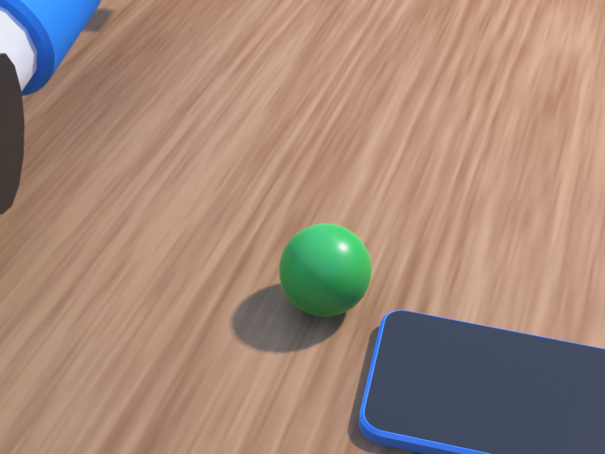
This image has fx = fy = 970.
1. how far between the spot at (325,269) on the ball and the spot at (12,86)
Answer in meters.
Straight line: 0.172 m.
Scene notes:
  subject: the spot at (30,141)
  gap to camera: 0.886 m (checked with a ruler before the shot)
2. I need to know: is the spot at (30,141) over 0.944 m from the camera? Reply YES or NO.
NO
